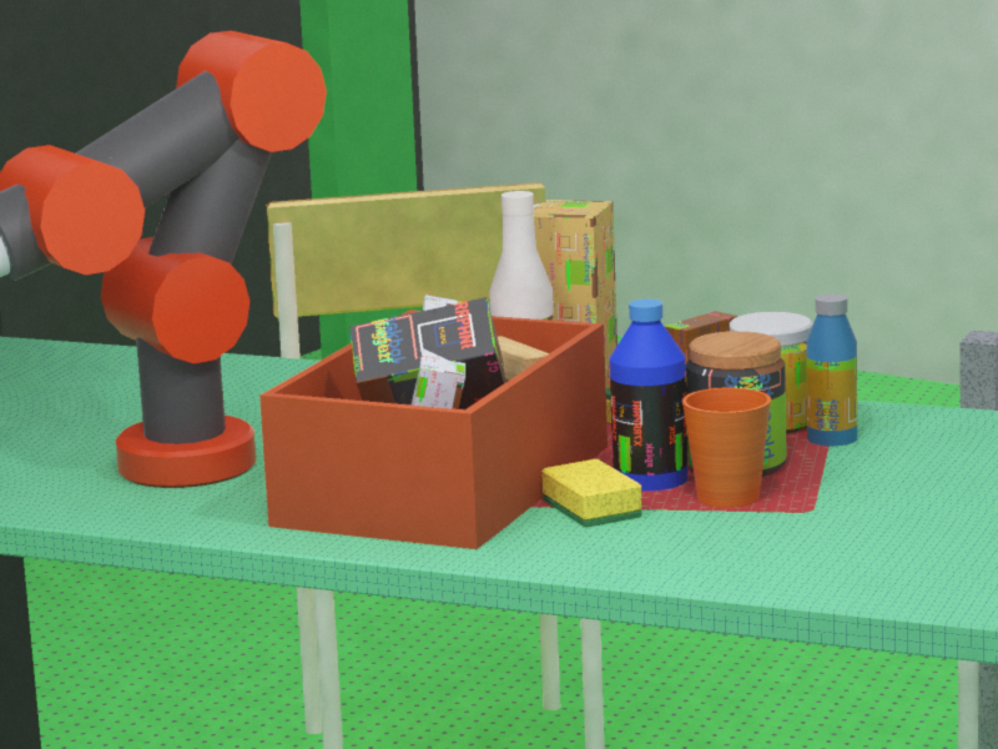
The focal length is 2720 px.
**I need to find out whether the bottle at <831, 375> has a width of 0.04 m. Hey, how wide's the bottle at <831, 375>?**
0.05 m

